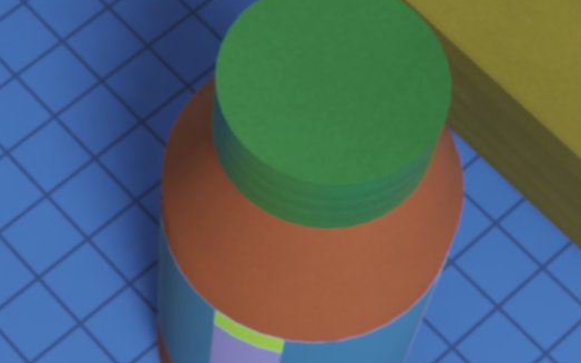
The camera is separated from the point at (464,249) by 31.4 cm.
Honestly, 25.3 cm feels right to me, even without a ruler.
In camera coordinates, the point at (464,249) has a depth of 31.4 cm.
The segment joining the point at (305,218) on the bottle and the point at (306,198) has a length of 0.6 cm.
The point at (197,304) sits 25 cm from the camera.
